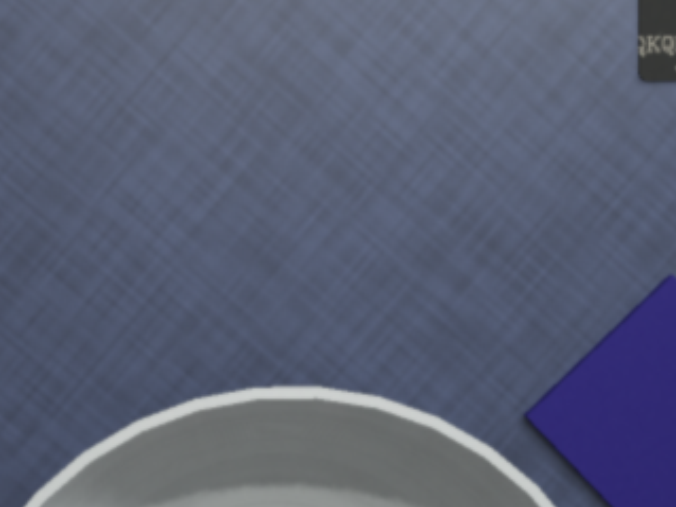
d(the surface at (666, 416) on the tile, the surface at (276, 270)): 143 mm
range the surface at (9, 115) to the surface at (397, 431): 163 mm
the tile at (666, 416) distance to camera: 291 mm
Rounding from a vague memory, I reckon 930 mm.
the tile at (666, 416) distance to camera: 291 mm
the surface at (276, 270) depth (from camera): 275 mm
